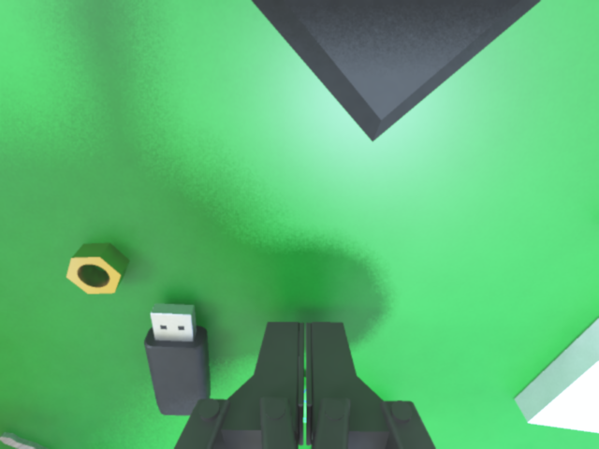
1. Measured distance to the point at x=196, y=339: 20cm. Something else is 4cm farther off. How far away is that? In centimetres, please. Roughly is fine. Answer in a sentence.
That comes to 24cm.
